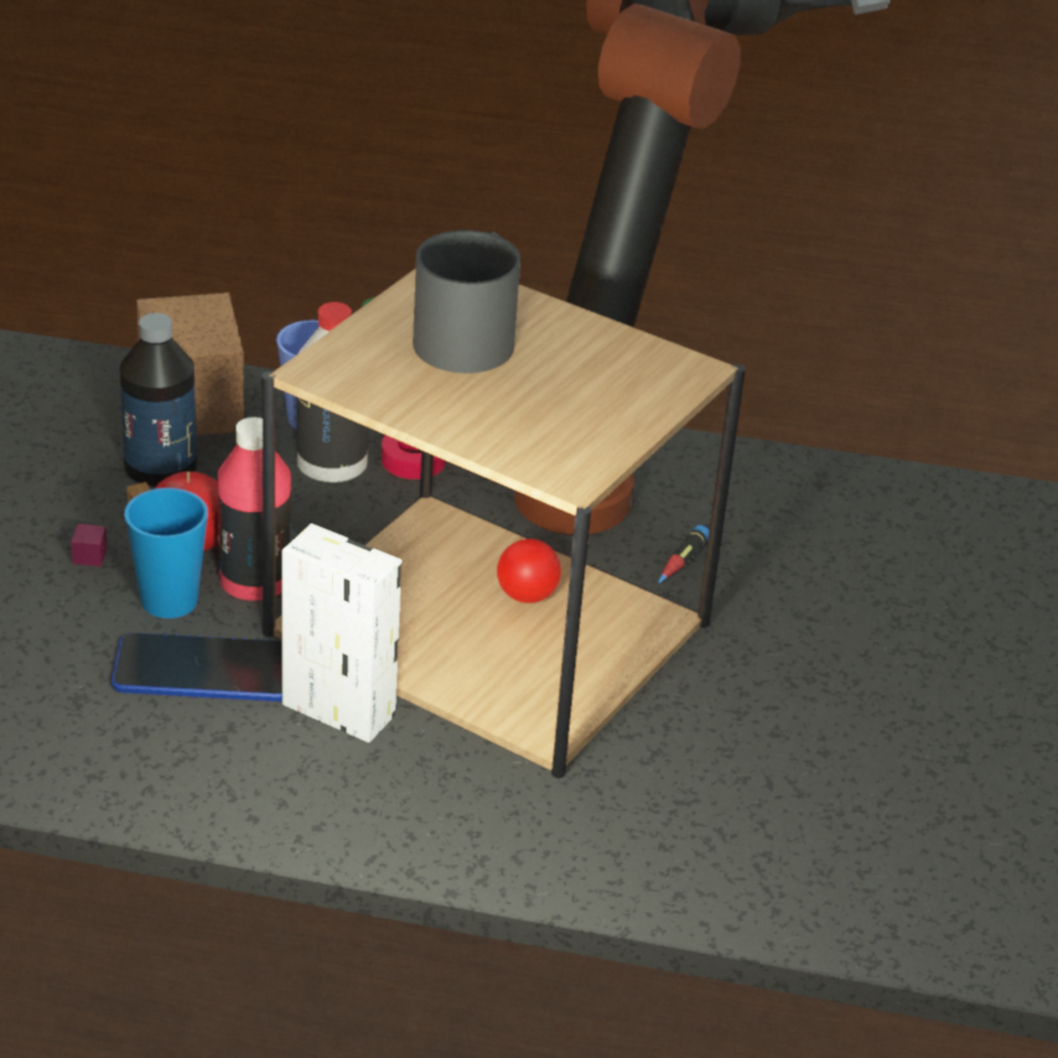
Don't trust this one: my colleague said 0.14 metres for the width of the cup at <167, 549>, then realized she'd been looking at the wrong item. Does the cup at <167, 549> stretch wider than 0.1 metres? No
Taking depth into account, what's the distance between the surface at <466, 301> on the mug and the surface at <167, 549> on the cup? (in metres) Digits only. 0.35
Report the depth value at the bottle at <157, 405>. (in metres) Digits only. 2.24
